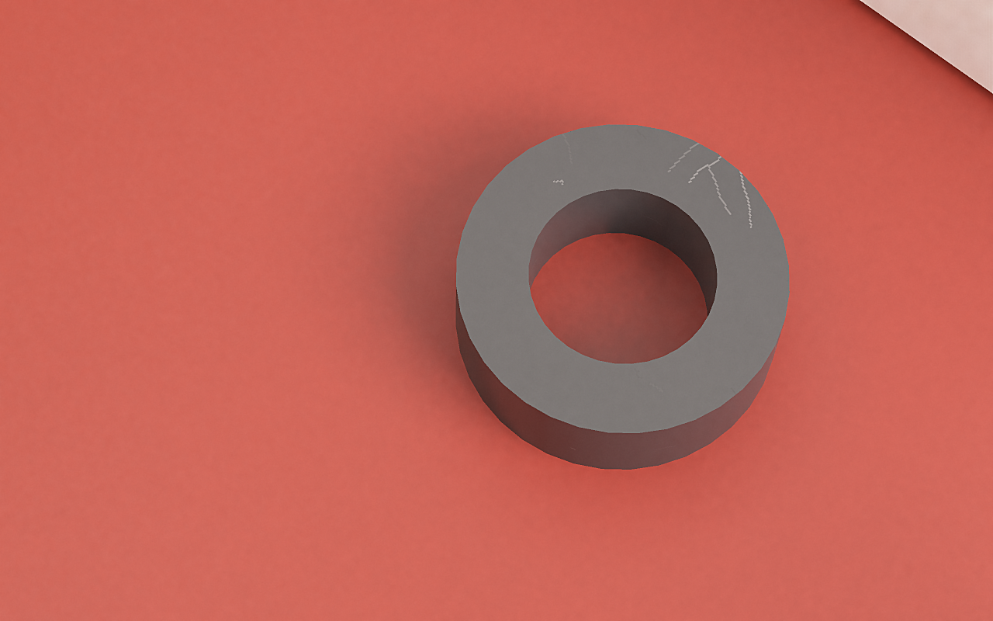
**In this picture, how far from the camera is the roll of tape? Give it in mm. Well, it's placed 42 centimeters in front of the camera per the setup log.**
420

